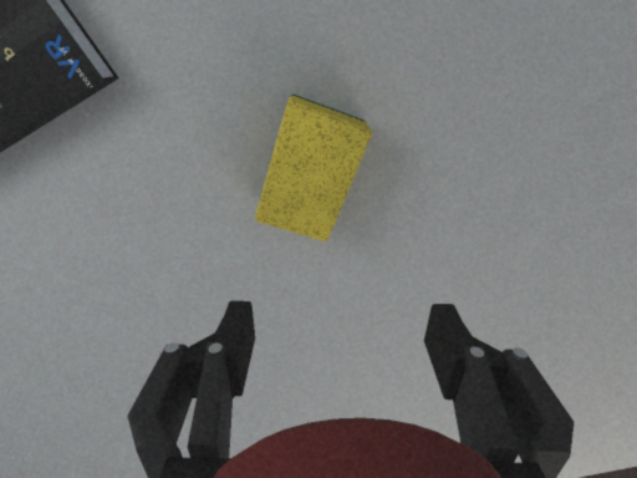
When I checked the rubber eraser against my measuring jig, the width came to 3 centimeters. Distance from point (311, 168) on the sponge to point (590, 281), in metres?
0.284 m
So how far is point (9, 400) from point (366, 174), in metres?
0.477 m
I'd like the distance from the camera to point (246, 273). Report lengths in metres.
0.31 m
